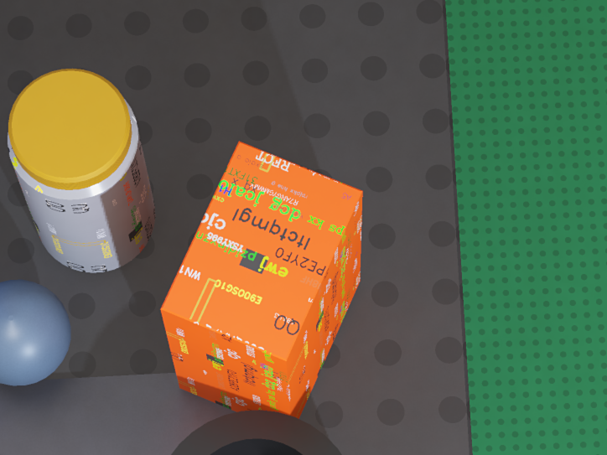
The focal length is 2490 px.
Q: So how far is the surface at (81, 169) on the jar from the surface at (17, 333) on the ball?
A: Around 116 mm.
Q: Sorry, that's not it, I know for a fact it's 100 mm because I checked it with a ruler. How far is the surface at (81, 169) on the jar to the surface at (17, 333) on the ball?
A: I get 100 mm.
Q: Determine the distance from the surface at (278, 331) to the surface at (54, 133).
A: I get 131 mm.
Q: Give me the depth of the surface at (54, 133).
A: Depth: 1061 mm.
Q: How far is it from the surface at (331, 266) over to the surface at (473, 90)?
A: I get 945 mm.
